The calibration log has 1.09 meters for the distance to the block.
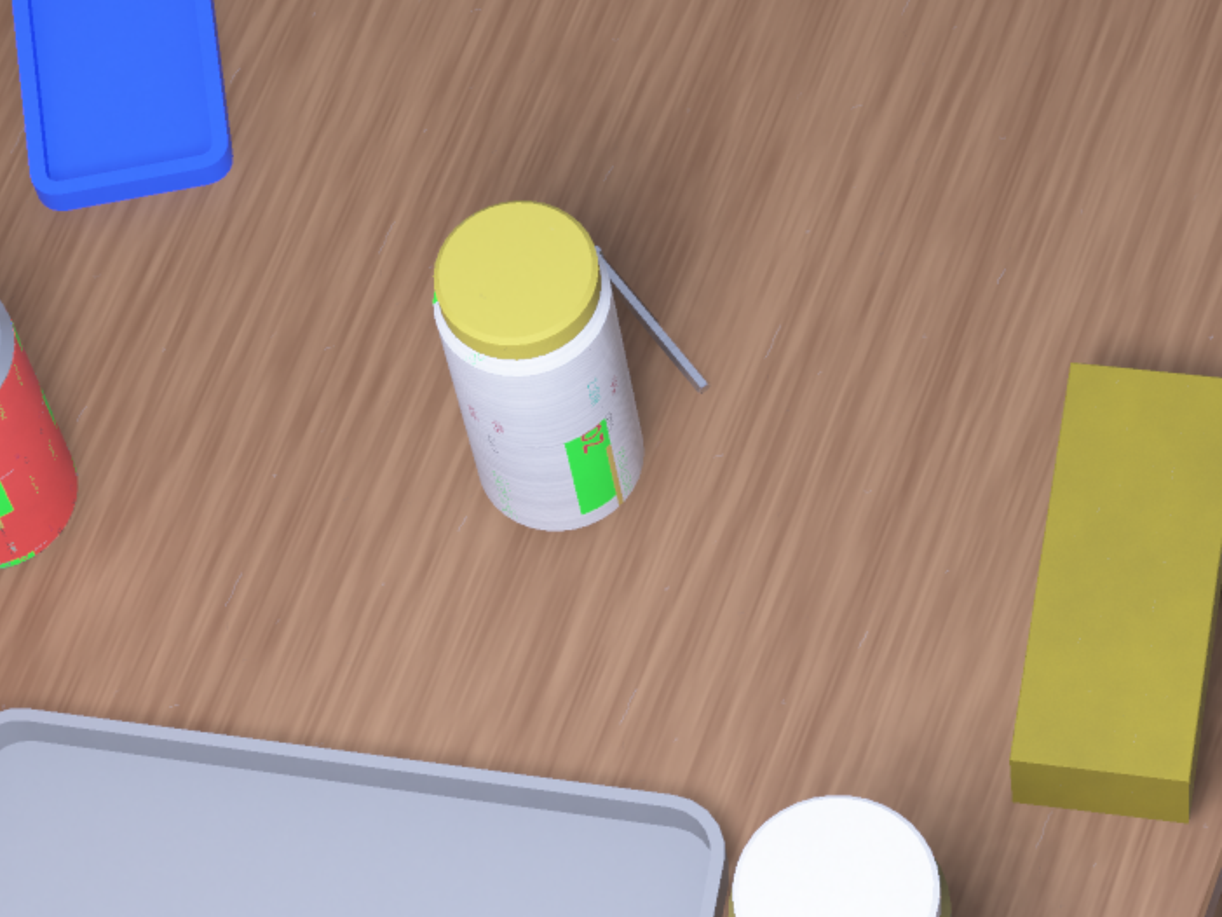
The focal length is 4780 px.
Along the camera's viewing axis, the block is 1.09 meters out.
